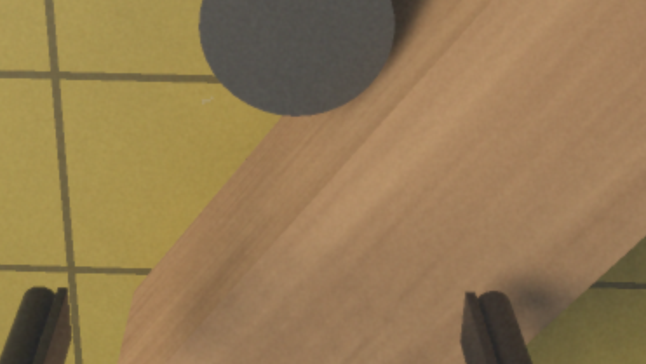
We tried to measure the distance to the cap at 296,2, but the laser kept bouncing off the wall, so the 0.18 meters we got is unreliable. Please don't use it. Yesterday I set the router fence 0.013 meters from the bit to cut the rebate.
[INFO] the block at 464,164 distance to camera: 0.162 meters.
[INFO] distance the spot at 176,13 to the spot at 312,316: 0.062 meters.
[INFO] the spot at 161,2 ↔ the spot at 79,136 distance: 0.033 meters.
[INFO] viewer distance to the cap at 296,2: 0.162 meters.
